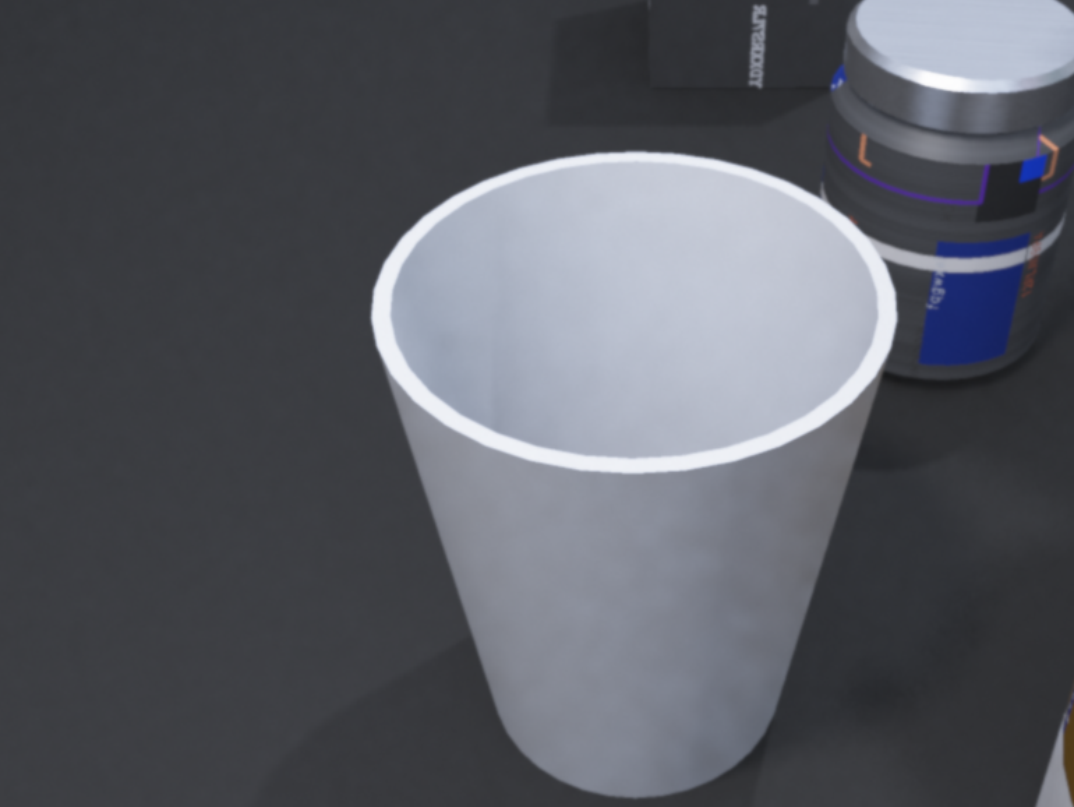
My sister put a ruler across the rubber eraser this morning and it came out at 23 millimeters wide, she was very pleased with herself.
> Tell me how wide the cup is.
81 millimeters
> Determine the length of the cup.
122 millimeters
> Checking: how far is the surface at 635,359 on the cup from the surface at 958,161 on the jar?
98 millimeters
